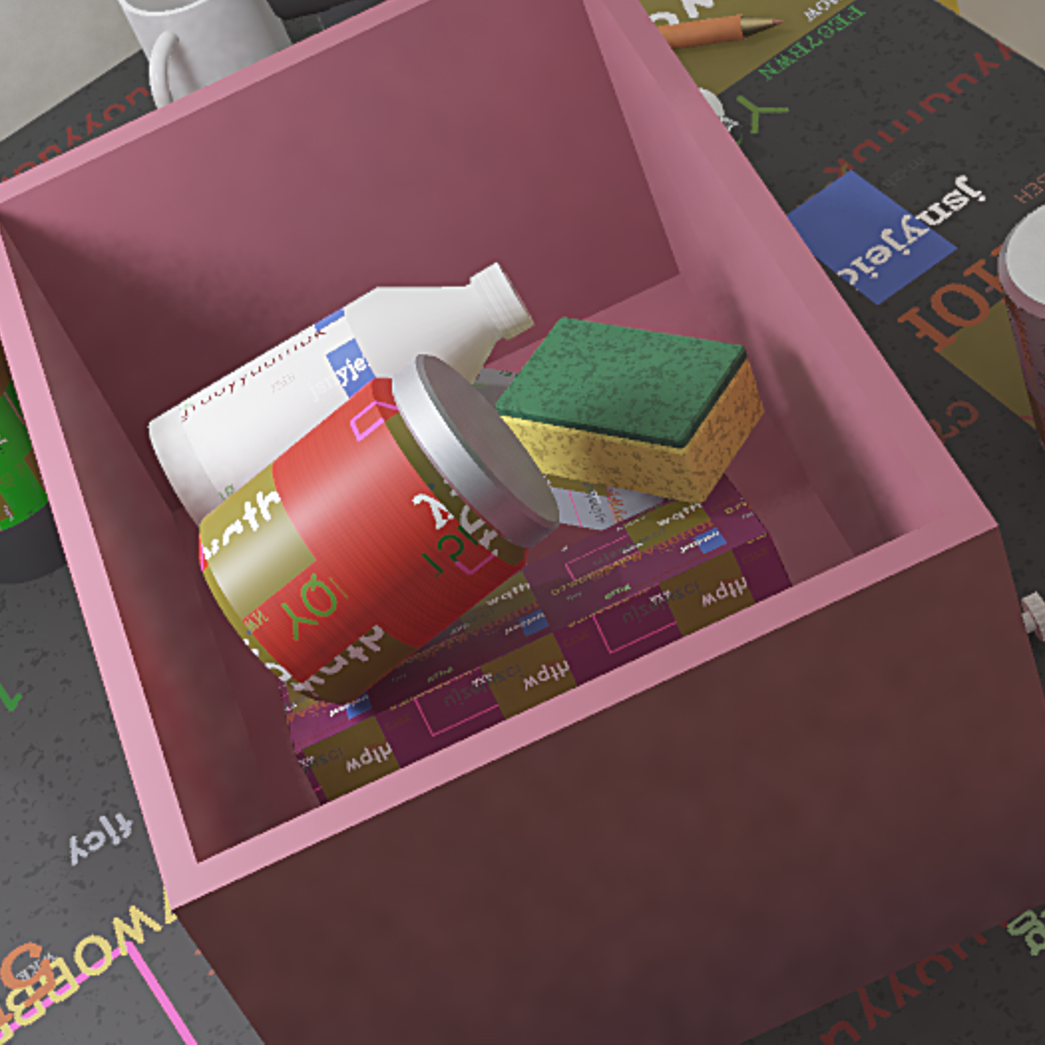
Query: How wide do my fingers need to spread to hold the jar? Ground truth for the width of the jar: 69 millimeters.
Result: 69 millimeters
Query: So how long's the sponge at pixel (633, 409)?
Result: Approximately 77 millimeters
